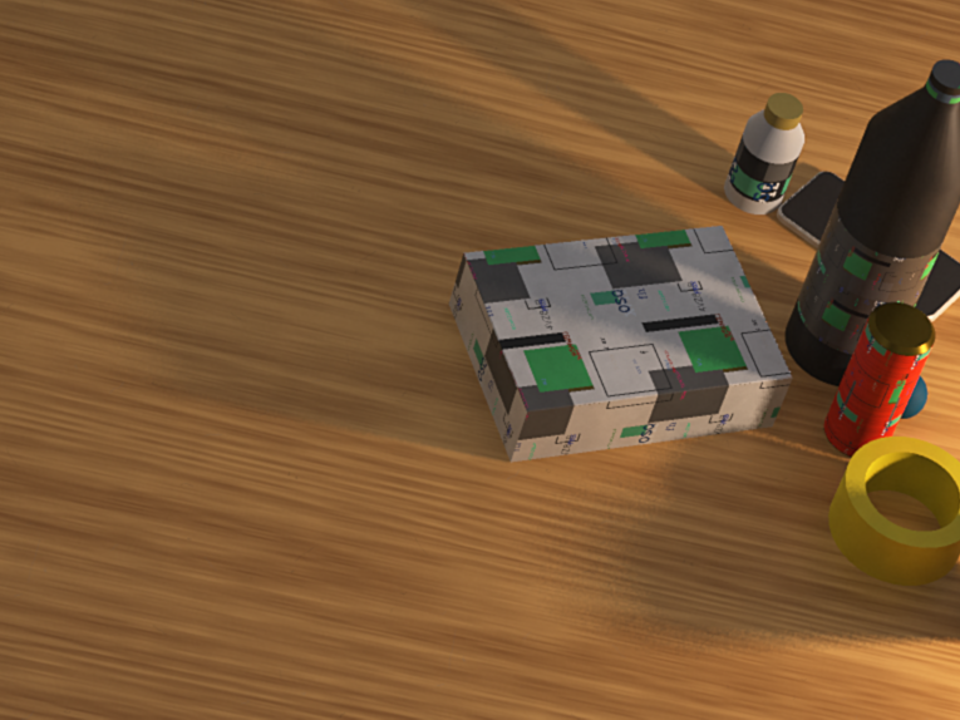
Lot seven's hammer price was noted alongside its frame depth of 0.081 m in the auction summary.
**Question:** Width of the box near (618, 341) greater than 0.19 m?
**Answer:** Yes

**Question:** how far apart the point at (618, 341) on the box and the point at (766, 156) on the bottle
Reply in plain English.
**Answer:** Straight-line distance, the point at (618, 341) on the box to the point at (766, 156) on the bottle: 0.25 m.

